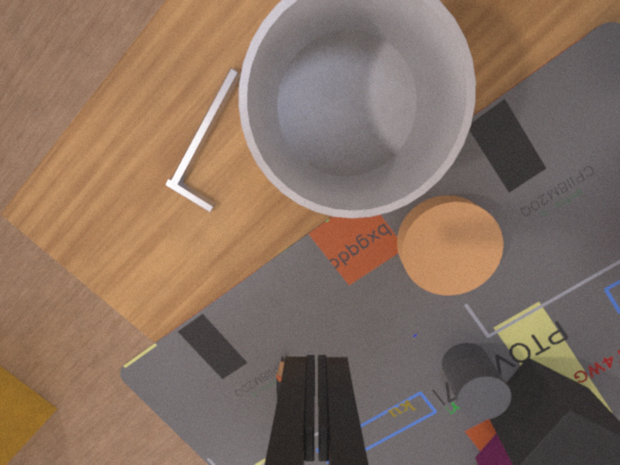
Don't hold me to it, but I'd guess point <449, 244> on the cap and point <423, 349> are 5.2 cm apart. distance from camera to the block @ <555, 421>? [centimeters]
22
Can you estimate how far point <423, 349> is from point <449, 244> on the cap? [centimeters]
8.3
